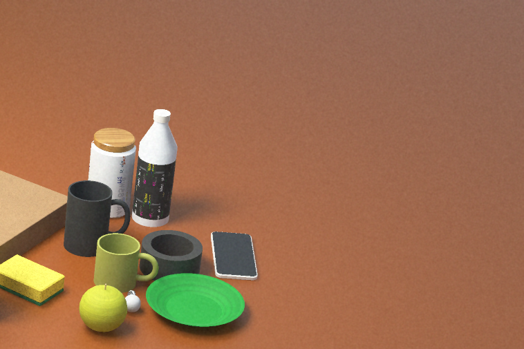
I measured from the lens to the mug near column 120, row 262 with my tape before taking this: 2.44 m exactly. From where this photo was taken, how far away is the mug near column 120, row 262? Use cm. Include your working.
Depth ≈ 244.0 cm, as given
There's nothing to calculate: the depth is 244.0 cm.
